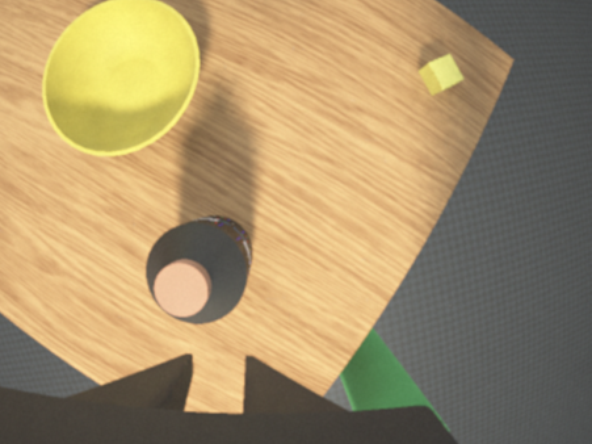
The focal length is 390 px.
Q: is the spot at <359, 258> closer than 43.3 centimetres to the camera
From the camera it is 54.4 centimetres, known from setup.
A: no
